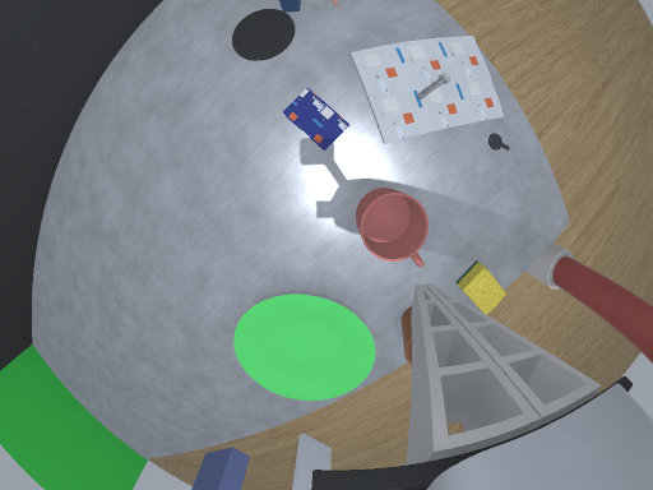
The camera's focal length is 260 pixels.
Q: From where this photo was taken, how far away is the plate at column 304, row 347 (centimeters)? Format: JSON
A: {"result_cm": 44.4}
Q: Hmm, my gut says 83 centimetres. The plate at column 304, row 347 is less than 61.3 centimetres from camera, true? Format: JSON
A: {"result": true}
